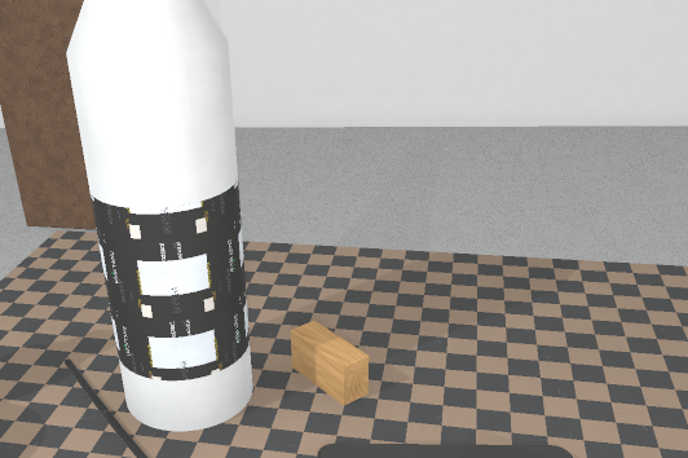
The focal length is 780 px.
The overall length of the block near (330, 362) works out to 0.067 m.
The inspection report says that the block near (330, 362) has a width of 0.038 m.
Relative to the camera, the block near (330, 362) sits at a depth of 0.528 m.
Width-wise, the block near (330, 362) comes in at 0.038 m.
